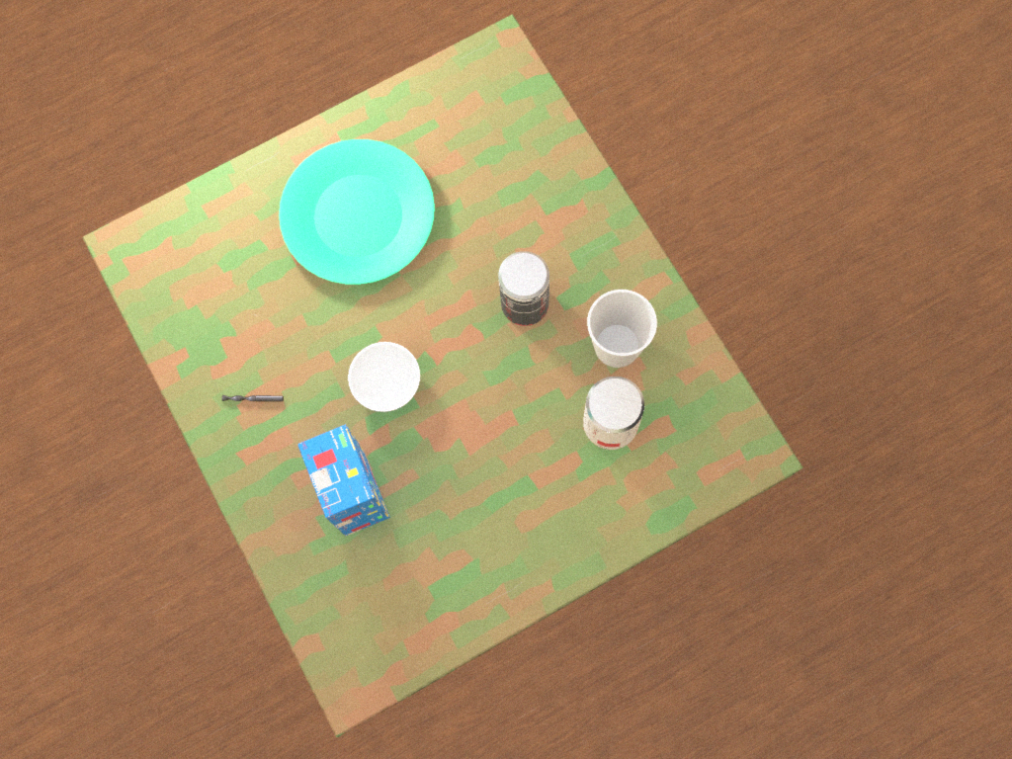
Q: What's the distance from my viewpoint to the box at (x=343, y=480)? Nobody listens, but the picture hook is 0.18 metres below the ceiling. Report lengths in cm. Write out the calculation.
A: Real span ≈ 7.0 cm
Opposite edges: (316, 491), (370, 470)
Span in the image = √((370 - 316)² + (491 - 470)²) = 58 px
Focal length ≈ 1260 px
Distance from the camera = focal length · real span / span in the image = 1260 · 7.0 / 58 = 152.1 cm
